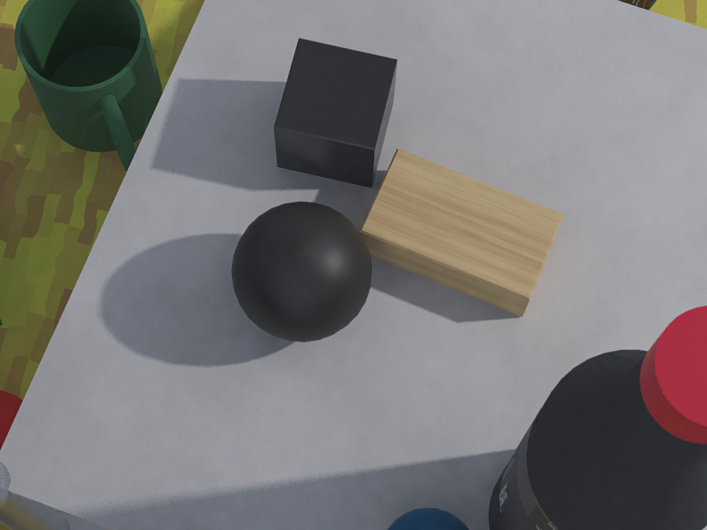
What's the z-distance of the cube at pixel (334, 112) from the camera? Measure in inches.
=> Approximately 22 in.
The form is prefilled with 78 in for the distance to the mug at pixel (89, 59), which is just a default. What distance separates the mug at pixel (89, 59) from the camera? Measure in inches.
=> Approximately 36 in.
